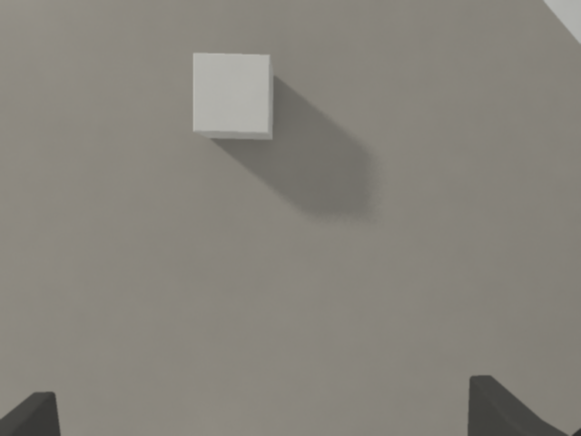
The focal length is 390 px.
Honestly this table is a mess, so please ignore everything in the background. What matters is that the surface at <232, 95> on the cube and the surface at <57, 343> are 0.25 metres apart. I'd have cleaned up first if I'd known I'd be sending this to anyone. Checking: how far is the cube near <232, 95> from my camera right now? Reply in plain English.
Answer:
The range from the camera to the cube near <232, 95> is 0.25 metres.
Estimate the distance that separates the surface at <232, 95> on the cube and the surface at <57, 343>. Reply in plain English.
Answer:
Taking depth into account, the surface at <232, 95> on the cube and the surface at <57, 343> are 0.25 metres apart.
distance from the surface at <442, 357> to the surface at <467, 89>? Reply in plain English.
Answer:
From the surface at <442, 357> to the surface at <467, 89> it is 0.216 metres.
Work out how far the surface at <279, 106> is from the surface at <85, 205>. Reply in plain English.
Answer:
Between the surface at <279, 106> and the surface at <85, 205>, the distance is 0.171 metres.
